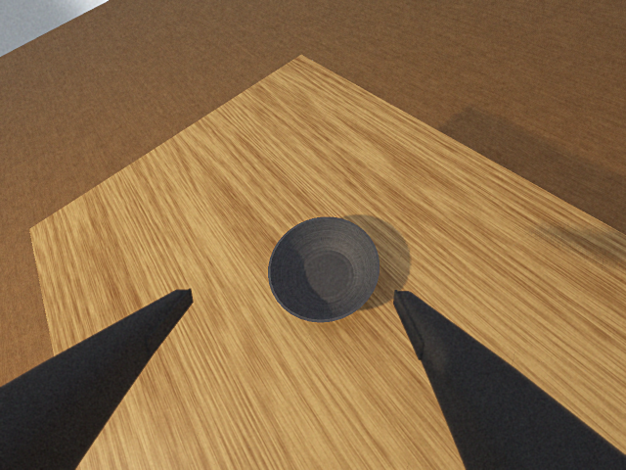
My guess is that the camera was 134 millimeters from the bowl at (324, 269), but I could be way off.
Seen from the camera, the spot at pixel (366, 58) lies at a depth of 1759 millimeters.
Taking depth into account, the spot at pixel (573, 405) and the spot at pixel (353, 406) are 200 millimeters apart.
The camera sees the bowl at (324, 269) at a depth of 359 millimeters.
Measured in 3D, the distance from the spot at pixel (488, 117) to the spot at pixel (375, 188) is 1310 millimeters.
